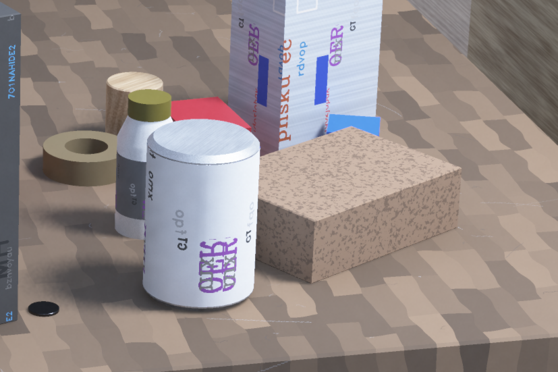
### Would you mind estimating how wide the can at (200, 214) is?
7 centimeters

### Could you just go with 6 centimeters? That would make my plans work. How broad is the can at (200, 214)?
7 centimeters

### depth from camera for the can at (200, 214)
180 centimeters

